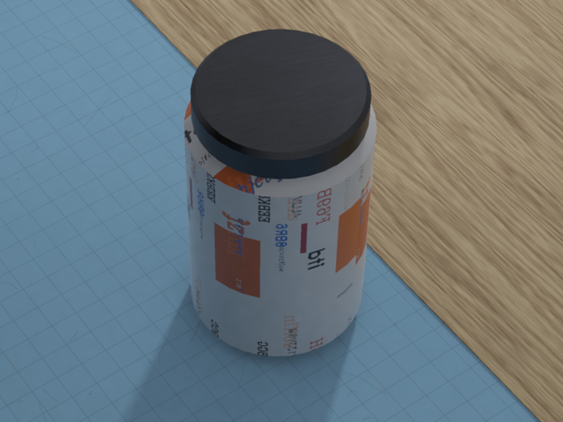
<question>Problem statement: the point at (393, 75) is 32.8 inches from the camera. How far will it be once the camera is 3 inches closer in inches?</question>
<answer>29.8 inches</answer>
